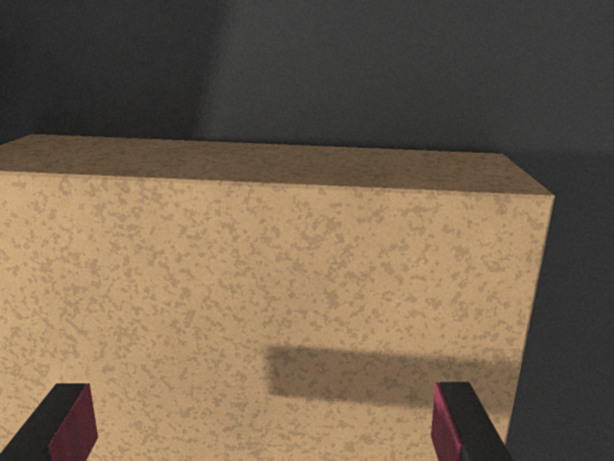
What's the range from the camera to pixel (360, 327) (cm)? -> 14.4 centimeters.
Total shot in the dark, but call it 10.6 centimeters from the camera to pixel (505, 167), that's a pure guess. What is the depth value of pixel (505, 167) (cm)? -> 15.4 centimeters.
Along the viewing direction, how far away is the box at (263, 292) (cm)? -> 14.2 centimeters.
